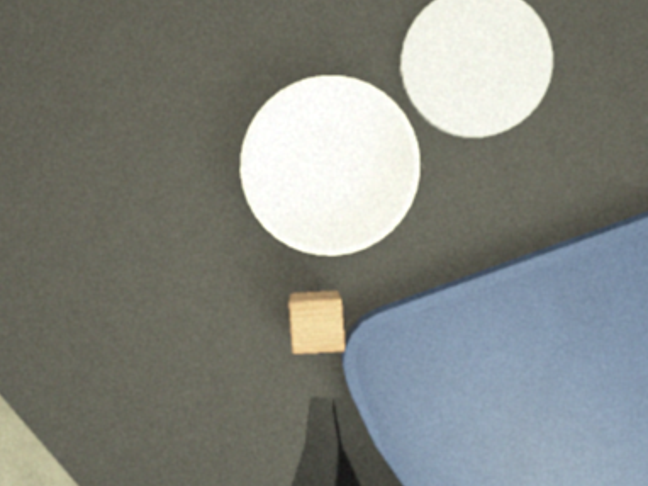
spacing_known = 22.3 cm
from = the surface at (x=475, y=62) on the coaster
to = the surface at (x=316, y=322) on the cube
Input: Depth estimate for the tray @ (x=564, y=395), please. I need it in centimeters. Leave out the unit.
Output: 31.2
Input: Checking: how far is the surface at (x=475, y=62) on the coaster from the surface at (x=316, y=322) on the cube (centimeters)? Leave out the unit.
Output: 22.3
